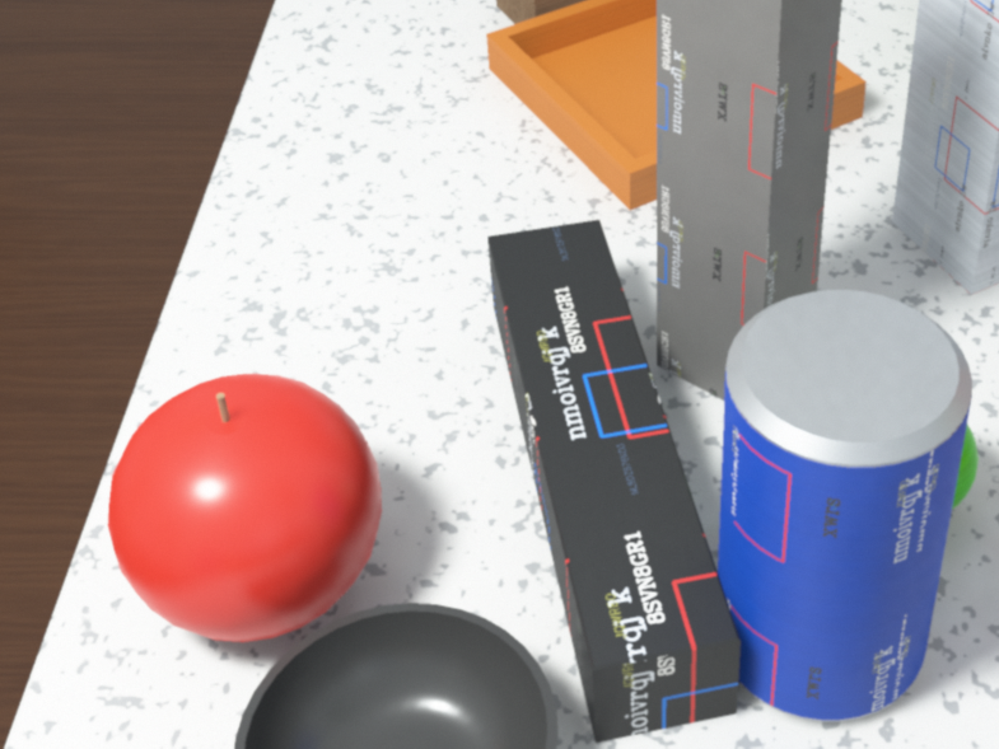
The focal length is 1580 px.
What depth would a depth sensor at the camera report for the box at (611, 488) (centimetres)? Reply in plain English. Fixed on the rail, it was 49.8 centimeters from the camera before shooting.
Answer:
The camera is separated from the box at (611, 488) by 49.8 centimeters.
